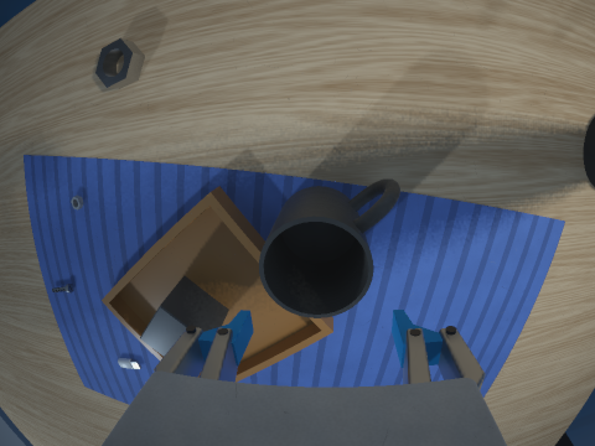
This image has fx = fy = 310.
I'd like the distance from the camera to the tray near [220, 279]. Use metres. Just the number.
0.28
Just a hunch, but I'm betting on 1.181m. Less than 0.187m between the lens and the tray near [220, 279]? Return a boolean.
false
